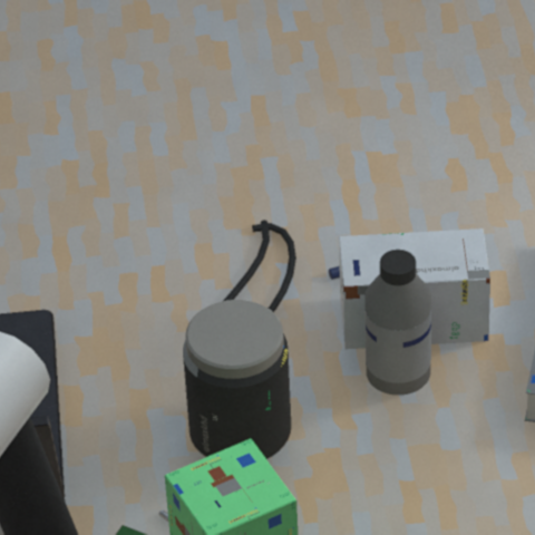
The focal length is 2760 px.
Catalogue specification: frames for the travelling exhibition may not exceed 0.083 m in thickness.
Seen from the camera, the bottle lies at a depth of 2.28 m.
